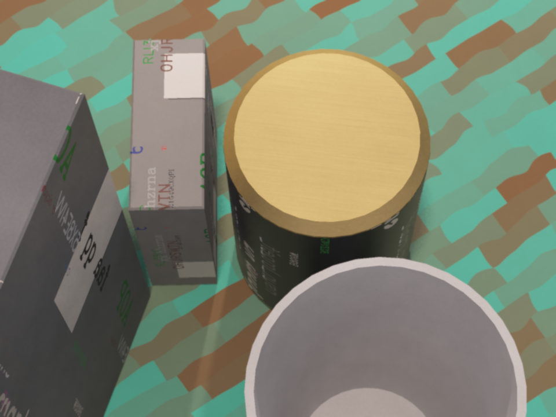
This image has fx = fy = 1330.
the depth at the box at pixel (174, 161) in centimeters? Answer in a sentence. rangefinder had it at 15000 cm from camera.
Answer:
It looks closer to 49.4 cm, so I'd double-check that 15000 cm.
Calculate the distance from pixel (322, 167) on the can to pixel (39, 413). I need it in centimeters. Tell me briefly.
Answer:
Estimated: 12.8 cm.
